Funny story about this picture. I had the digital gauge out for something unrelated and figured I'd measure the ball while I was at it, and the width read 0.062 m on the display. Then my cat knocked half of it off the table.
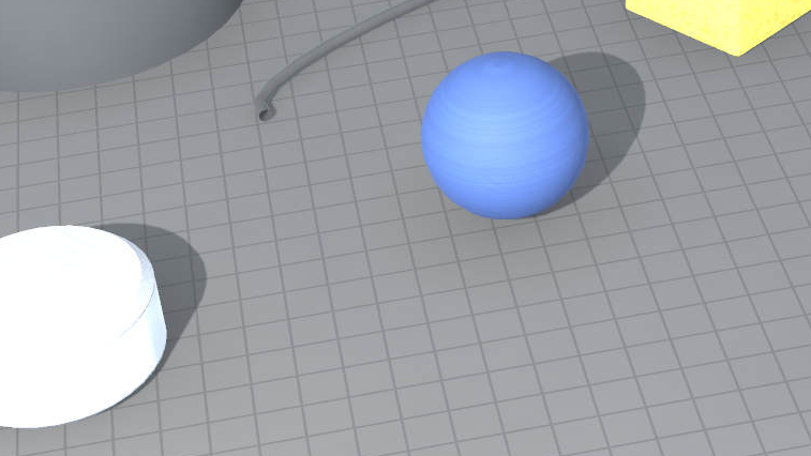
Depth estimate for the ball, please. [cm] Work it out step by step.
Actual size = 6.2 cm, as given
Endpoints: (421, 135), (588, 135)
Size in the image = 588 - 421 = 167 px
Focal length: about 2270 px
Distance = focal length * actual size / size in the image = 2270 * 6.2 / 167 = 84.3 cm
